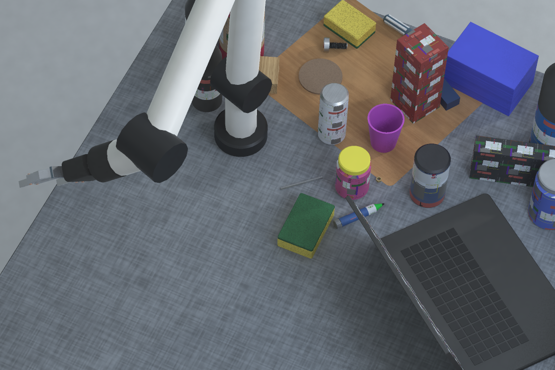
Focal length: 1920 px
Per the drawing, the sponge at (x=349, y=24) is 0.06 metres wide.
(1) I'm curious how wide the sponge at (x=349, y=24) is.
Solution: 0.06 metres
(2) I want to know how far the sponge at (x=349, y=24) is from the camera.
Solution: Approx. 3.5 metres
